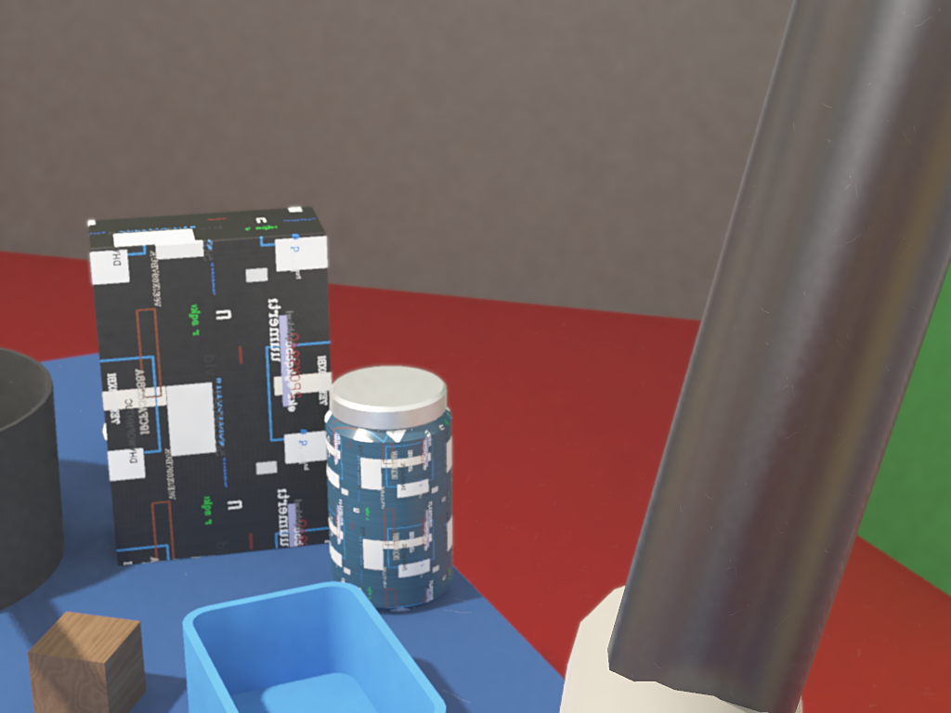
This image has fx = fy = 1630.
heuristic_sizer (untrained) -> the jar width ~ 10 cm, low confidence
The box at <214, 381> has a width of 14.1 cm.
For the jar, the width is 7.4 cm.
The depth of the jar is 95.2 cm.
